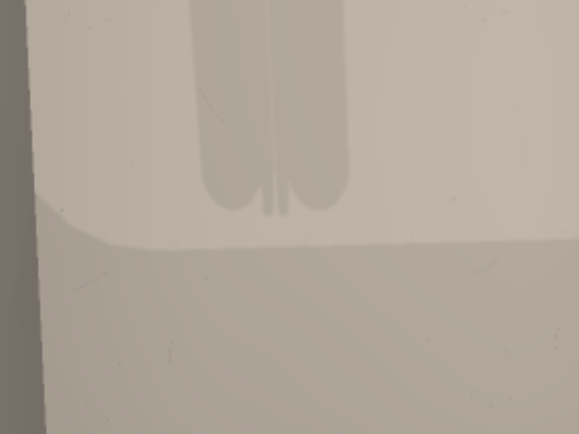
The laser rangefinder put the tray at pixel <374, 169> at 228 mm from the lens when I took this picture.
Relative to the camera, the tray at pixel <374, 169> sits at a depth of 228 mm.
